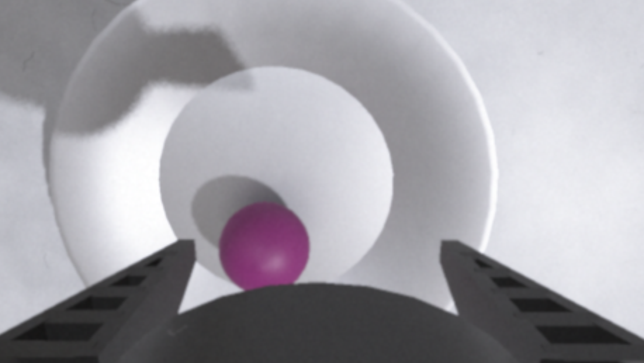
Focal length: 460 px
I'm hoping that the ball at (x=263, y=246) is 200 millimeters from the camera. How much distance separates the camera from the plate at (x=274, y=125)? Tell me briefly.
The distance between the lens and the plate at (x=274, y=125) is 206 millimeters.
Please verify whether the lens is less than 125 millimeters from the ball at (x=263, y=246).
No
